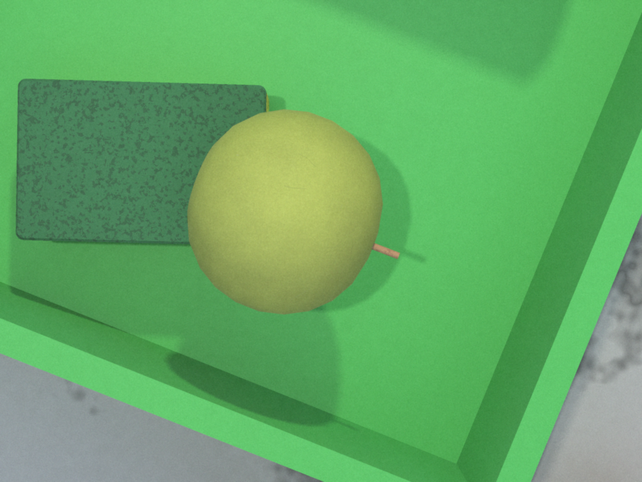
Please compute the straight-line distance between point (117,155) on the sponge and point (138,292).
About 7.1 cm, straight-line.
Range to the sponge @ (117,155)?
The depth is 42.5 cm.
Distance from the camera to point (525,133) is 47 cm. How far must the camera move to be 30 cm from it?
That would be 17 cm.
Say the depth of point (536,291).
45.6 cm from the camera.
